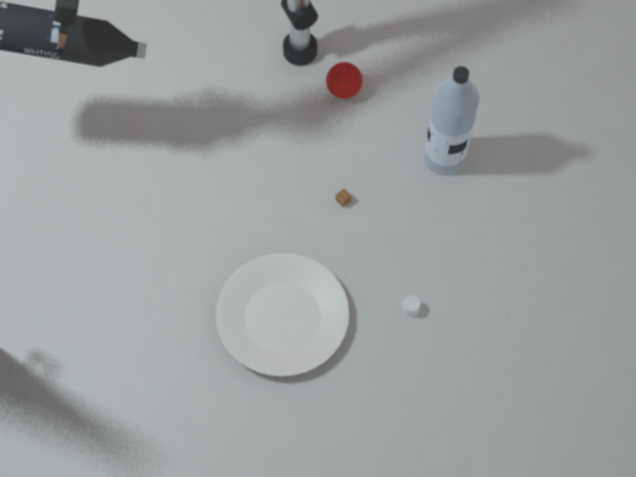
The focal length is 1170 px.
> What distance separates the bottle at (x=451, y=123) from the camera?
Roughly 226 centimeters.
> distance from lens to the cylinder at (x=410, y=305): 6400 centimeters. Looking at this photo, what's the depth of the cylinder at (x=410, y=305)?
6400 centimeters can't be right. It looks like about 228 centimeters.
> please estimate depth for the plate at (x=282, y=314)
Roughly 230 centimeters.
